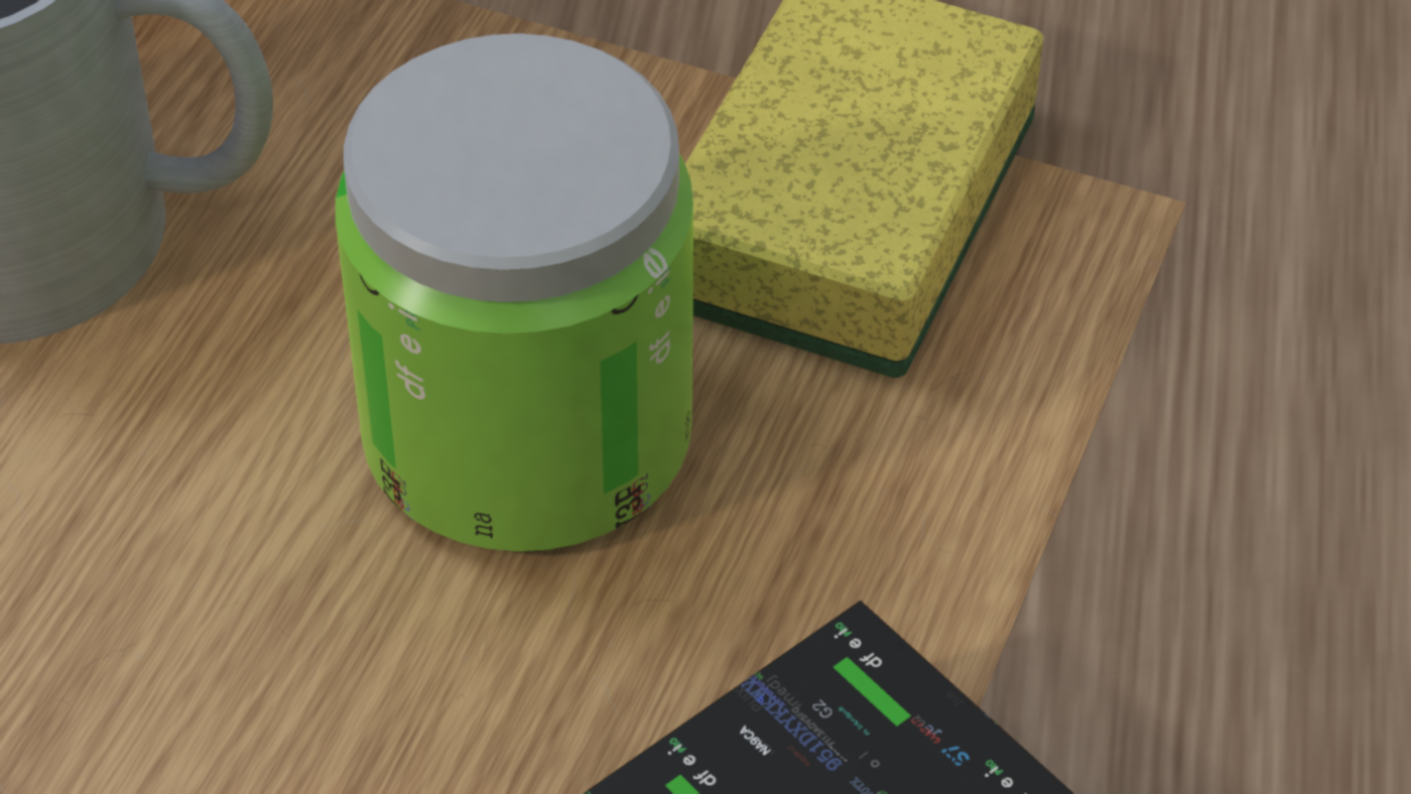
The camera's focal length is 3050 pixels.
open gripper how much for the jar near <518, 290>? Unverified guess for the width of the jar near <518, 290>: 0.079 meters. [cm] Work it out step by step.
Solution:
Depth ≈ 74.1 cm
Endpoints: (344, 292), (691, 292)
Span in the image = 691 − 344 = 347 px
True span = depth × span in the image ÷ focal length = 74.1 × 347 ÷ 3050 = 8.4 cm
